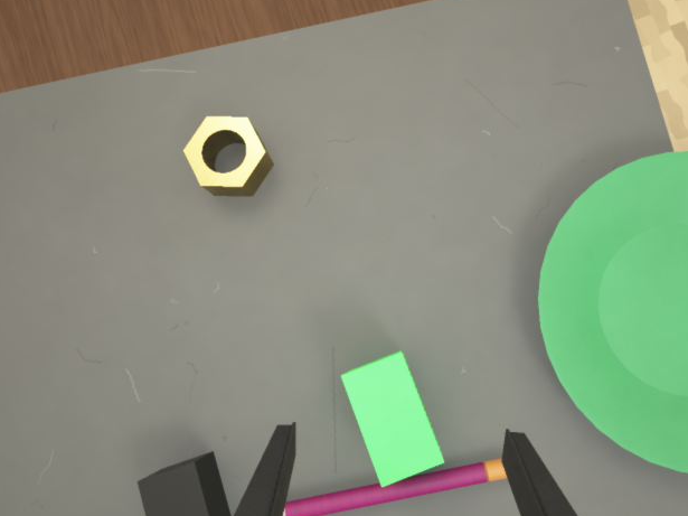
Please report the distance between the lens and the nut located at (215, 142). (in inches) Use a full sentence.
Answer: The depth at the nut located at (215, 142) is 11.8 in.
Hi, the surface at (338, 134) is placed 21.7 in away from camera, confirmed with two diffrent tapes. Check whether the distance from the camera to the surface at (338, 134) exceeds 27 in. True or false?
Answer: false
